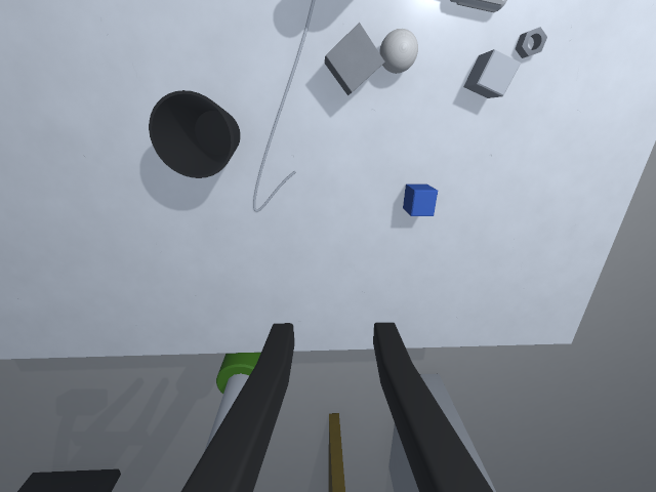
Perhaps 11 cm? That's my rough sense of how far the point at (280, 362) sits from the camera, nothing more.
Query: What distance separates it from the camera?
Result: The camera is 10.2 cm from the point at (280, 362).
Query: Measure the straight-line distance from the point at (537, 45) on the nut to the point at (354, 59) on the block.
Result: Roughly 22.6 cm.
